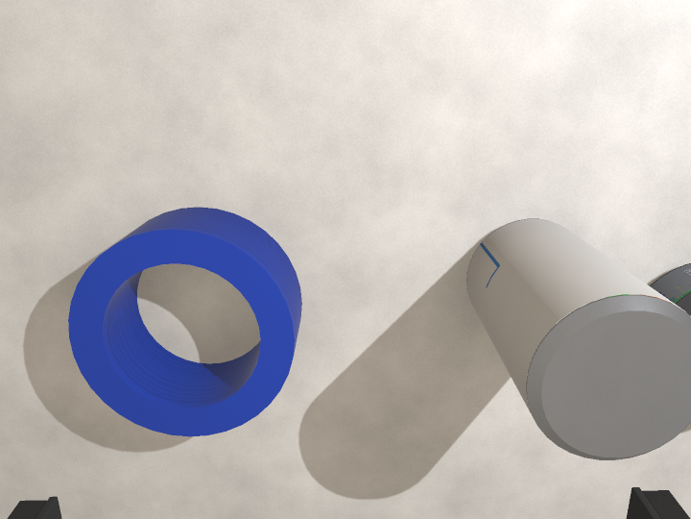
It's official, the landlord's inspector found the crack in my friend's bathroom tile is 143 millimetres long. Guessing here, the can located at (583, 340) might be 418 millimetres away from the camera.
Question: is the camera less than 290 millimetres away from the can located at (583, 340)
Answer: Yes

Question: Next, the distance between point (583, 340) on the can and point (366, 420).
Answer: Approx. 178 millimetres

